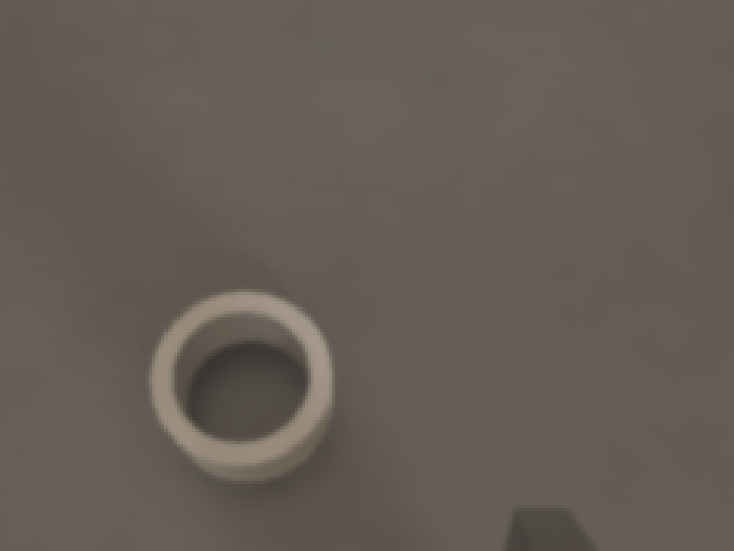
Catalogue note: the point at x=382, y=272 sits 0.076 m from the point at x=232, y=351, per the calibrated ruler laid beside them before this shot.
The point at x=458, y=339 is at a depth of 0.339 m.
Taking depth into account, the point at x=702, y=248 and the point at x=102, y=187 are 0.273 m apart.
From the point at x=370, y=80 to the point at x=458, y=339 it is 0.142 m.
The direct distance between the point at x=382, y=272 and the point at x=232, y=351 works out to 0.076 m.
